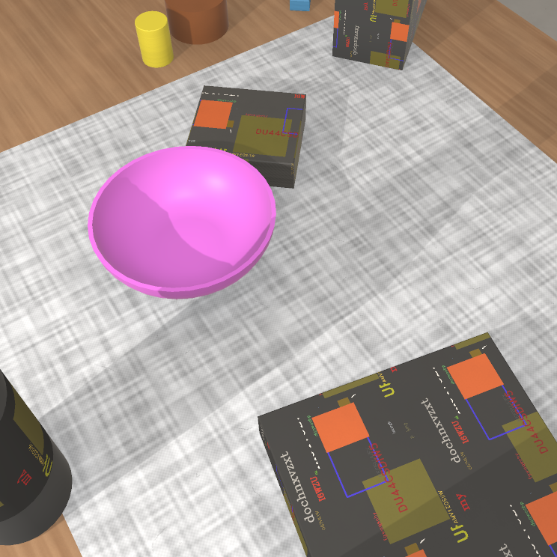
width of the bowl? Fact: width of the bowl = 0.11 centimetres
It looks closer to 12.5 centimetres, so I'd double-check that 0.11 centimetres.

